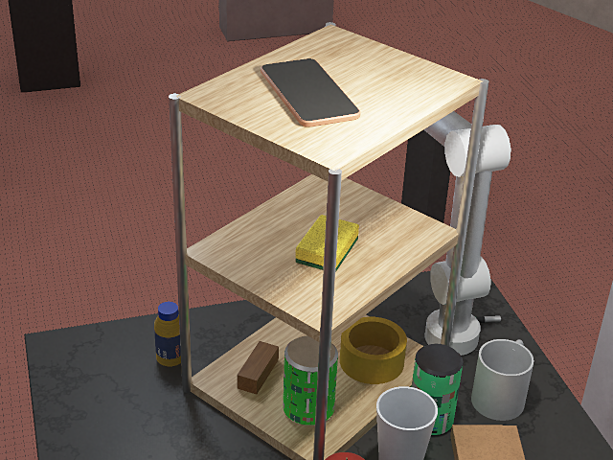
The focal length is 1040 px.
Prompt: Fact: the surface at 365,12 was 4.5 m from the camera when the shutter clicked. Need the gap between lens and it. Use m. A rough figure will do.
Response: 4.5

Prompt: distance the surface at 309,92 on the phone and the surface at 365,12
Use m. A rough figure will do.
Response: 3.3

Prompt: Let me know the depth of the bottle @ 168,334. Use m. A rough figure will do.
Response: 1.6

